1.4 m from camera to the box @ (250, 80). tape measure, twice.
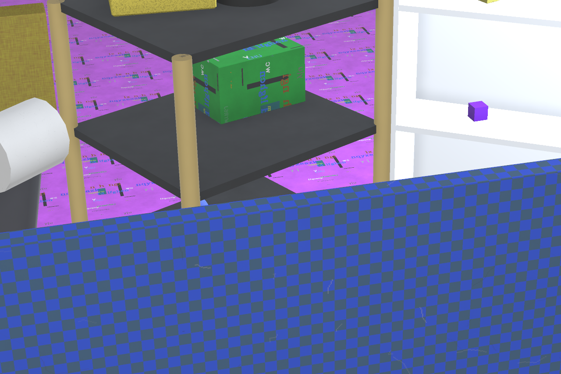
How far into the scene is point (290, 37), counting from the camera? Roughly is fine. The camera is 4.44 m from point (290, 37).
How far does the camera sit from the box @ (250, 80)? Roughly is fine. That's 1.4 m.
